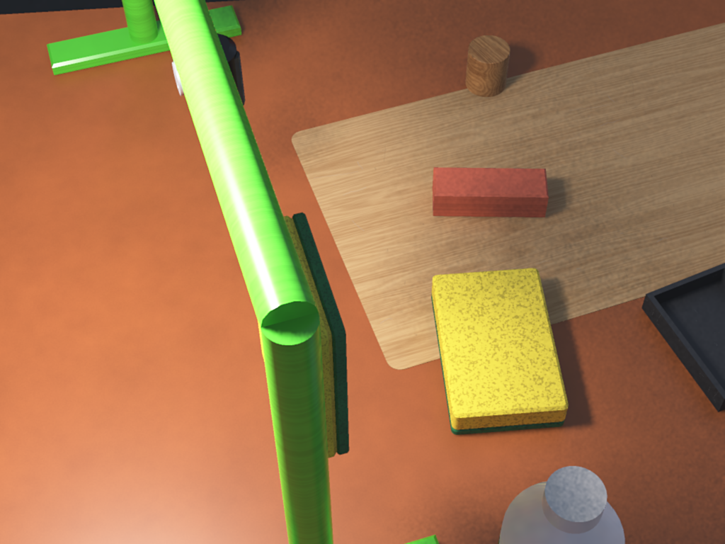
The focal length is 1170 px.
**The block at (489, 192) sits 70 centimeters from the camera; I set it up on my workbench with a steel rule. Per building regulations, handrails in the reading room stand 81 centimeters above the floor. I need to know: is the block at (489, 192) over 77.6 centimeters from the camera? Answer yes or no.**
No

